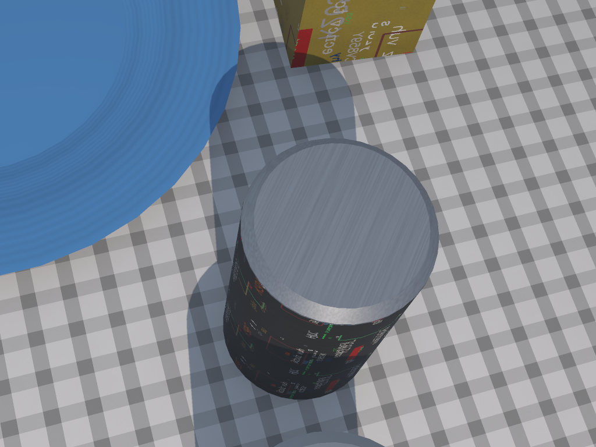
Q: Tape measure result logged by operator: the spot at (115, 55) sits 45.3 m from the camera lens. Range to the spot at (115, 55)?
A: Roughly 45.3 cm. The 45.3 m figure must have the wrong number or unit.
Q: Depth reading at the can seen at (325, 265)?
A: approximately 29.8 cm
